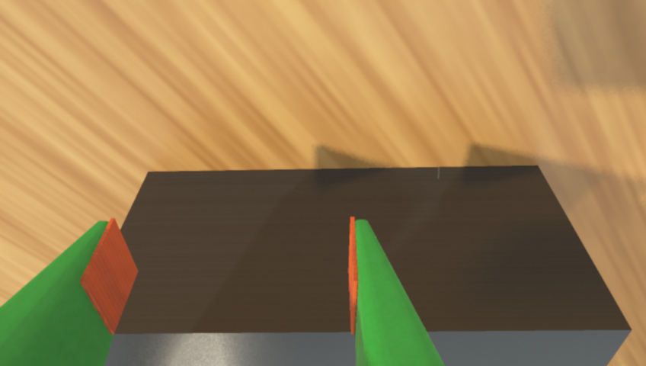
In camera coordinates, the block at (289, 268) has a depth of 0.123 meters.
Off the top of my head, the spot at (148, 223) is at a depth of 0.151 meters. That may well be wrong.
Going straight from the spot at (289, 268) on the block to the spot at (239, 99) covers 0.053 meters.
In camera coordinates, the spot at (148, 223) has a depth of 0.138 meters.
